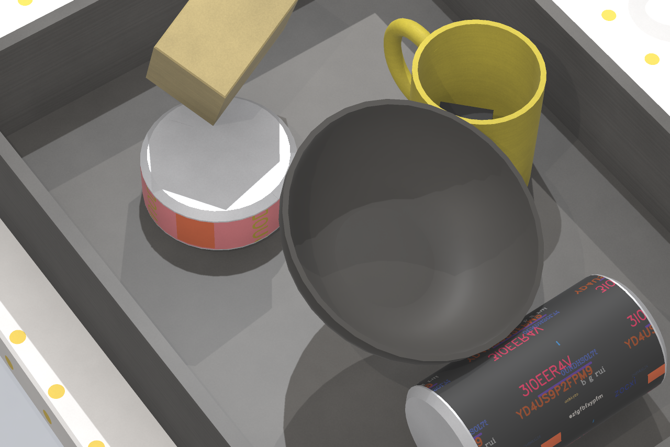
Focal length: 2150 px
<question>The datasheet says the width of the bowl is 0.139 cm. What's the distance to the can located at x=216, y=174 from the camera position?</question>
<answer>1.148 m</answer>
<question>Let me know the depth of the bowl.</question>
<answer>1.109 m</answer>
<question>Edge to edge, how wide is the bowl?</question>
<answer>I think there's been a mix-up: it looks like 0.139 m, not 0.139 cm.</answer>
